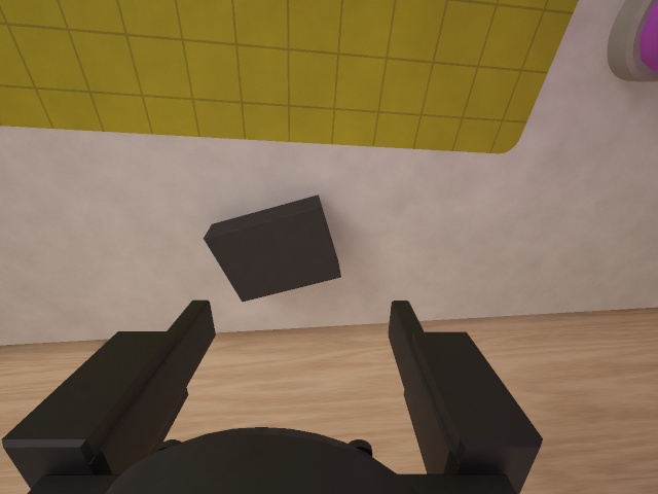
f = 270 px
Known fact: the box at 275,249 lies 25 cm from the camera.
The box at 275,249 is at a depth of 25 cm.
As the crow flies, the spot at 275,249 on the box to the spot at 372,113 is 14 cm.
